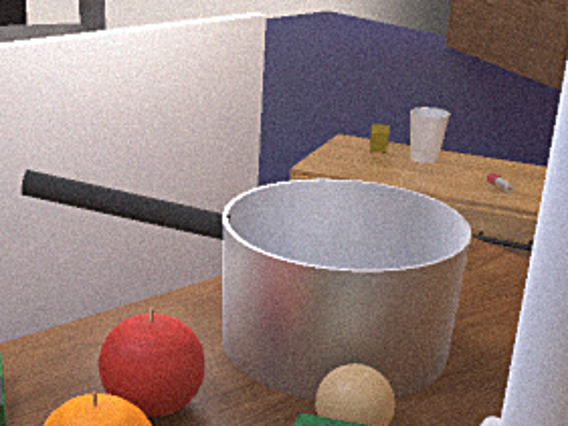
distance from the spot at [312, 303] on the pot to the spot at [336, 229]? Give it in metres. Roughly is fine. Approximately 0.19 meters.
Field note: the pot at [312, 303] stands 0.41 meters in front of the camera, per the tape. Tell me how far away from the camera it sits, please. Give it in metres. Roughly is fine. 0.41 meters.
